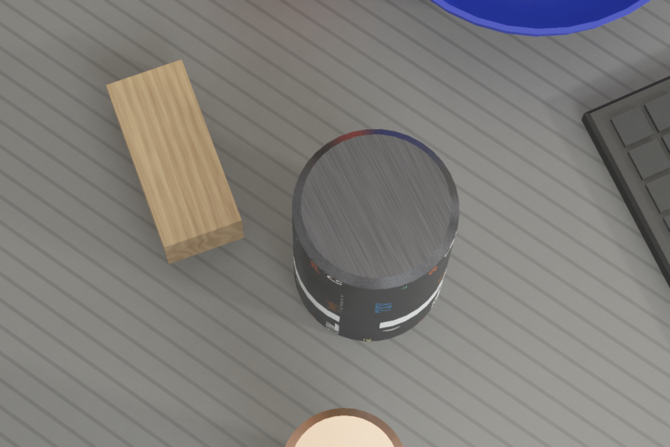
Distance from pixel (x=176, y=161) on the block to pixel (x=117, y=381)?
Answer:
11.1 centimeters.
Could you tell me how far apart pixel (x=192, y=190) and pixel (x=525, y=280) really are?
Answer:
17.2 centimeters.
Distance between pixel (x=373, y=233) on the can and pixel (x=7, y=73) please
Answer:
24.4 centimeters.
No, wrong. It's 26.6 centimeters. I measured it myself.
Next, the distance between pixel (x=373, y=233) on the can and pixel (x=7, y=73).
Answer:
26.6 centimeters.
